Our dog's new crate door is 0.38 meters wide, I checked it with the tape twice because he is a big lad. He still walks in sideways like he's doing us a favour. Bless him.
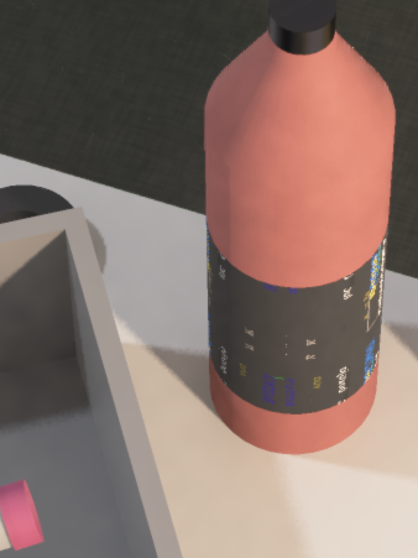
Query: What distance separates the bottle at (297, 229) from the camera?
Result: 1.4 meters.
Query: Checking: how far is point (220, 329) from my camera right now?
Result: 1.51 meters.
